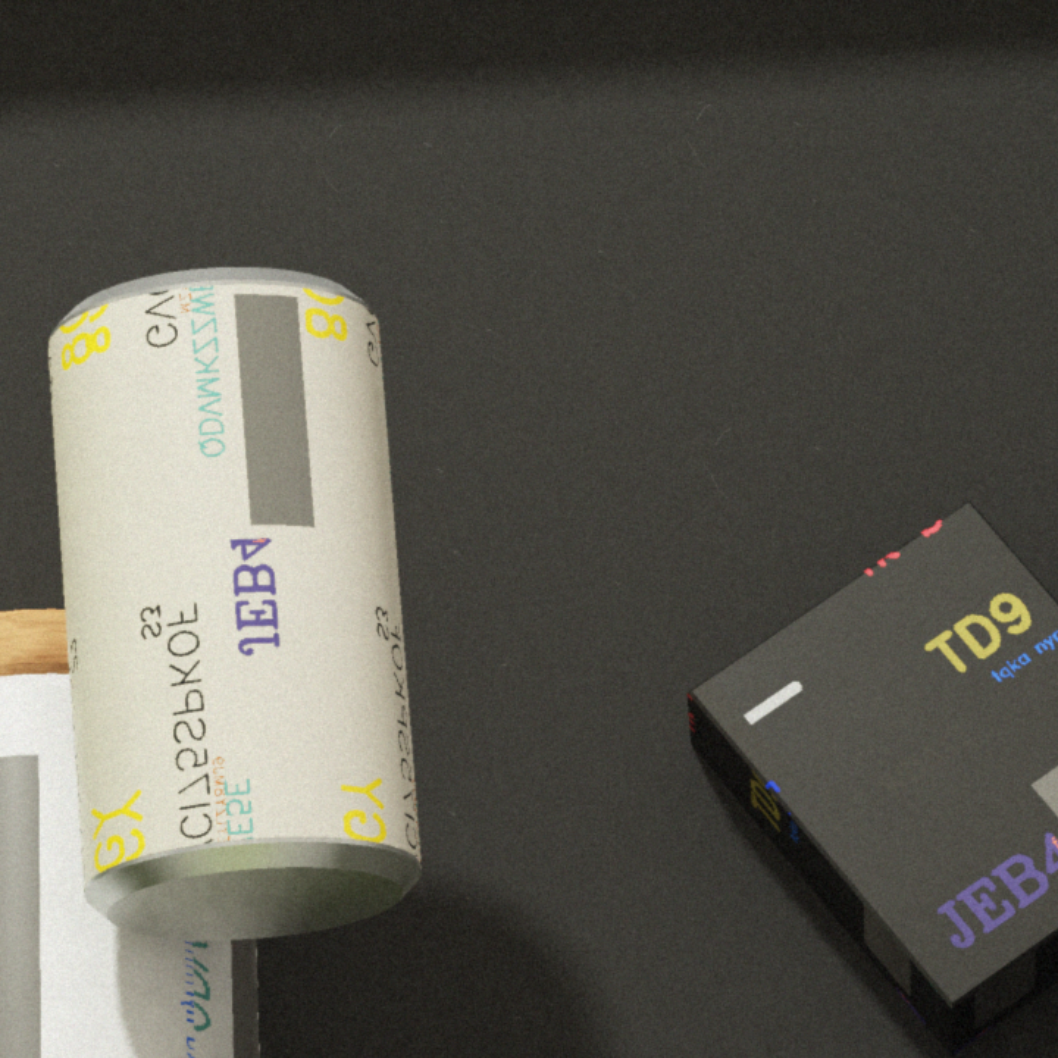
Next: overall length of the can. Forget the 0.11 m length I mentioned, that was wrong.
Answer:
0.13 m
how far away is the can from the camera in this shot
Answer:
1.36 m
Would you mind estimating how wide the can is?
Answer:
0.07 m
